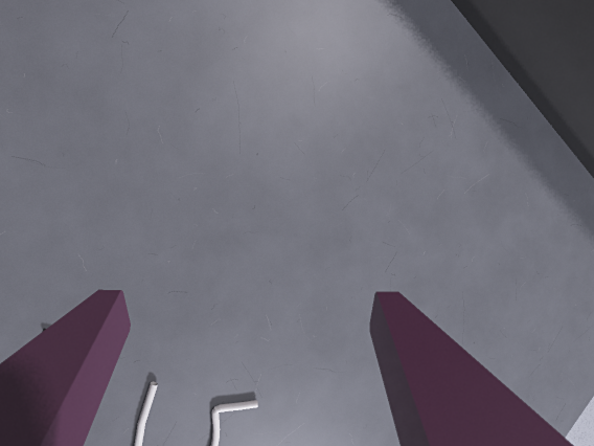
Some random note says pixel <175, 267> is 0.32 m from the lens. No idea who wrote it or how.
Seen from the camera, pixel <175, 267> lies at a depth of 0.329 m.
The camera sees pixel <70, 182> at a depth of 0.296 m.
